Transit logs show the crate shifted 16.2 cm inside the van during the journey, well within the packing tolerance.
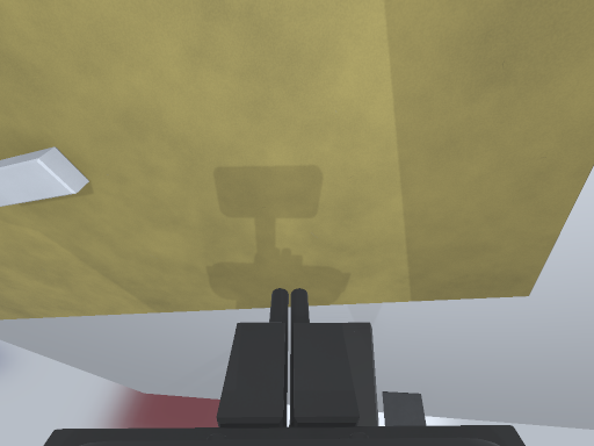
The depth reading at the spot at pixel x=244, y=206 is 19.2 cm.
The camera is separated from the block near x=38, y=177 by 17.3 cm.
